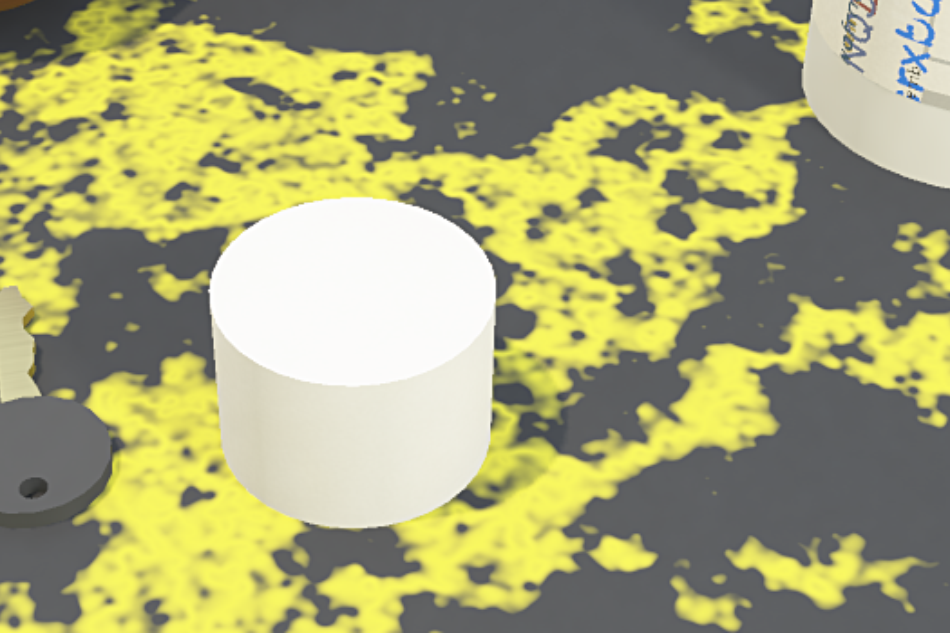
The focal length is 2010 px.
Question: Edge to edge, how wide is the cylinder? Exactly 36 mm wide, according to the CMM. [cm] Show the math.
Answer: Physical span = 3.6 cm (from the question)
Answer: 3.6 cm
